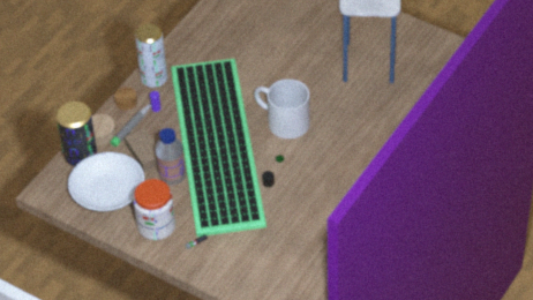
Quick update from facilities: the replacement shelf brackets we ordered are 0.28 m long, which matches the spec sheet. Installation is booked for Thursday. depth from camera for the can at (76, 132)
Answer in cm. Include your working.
Actual span ≈ 11.8 cm
Edges: (71, 101), (81, 161)
Span in the image = √((81 - 71)² + (161 - 101)²) = 61 px
Focal length ≈ 1680 px
Distance = focal length × actual span / span in the image = 1680 × 11.8 / 61 = 325.0 cm
